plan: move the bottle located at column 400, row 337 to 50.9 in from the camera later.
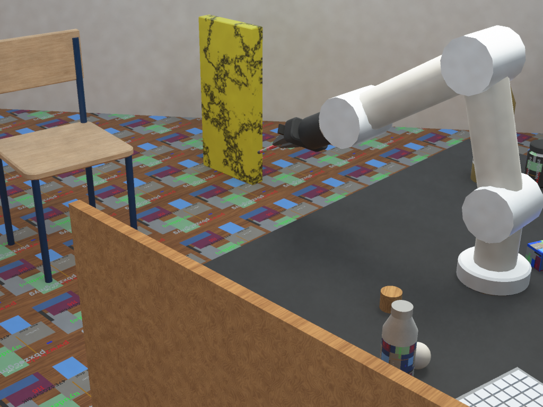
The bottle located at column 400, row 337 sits 42.1 in from the camera.
